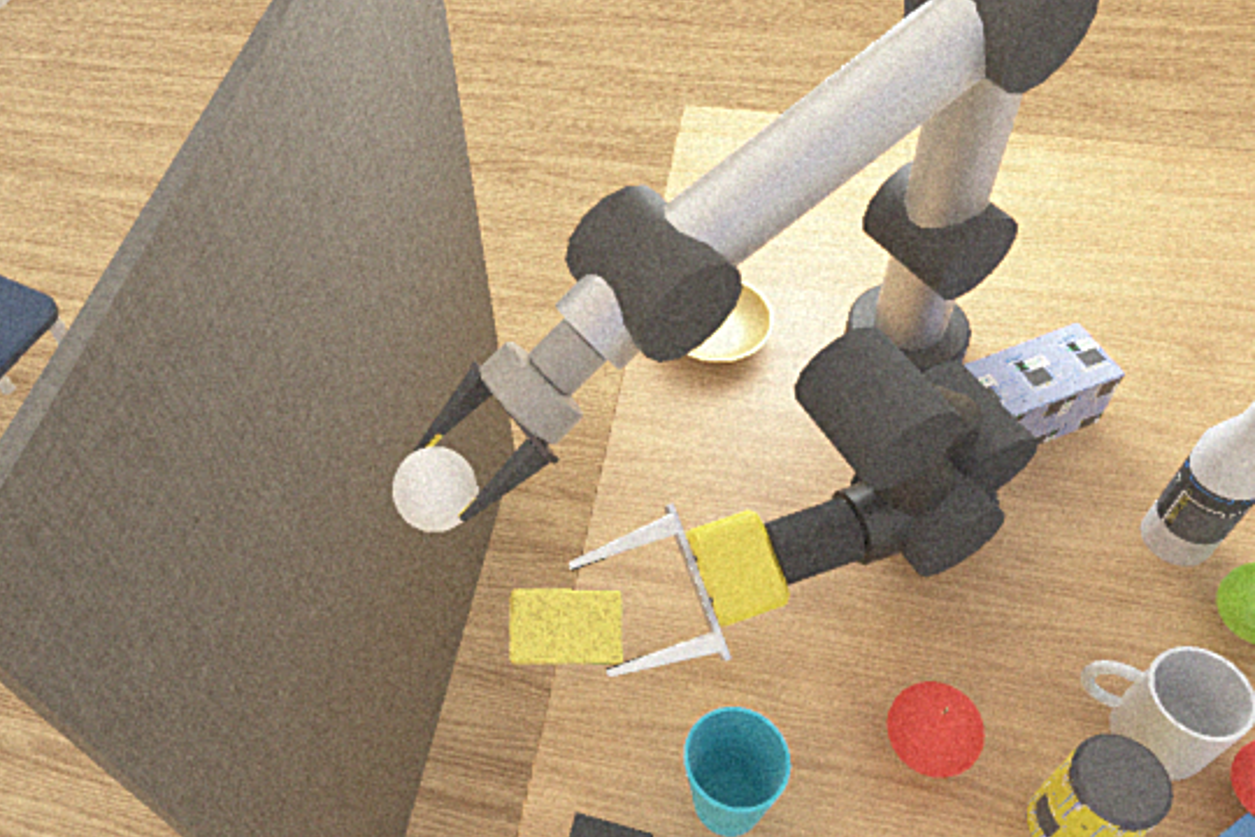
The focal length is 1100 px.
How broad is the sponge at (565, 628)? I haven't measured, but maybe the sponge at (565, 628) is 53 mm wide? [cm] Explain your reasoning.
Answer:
Depth ≈ 86.7 cm
Edges: (565, 591), (565, 663)
Size in the image = 663 − 591 = 72 px
Physical size = depth × size in the image ÷ focal length = 86.7 × 72 ÷ 1100 = 5.7 cm
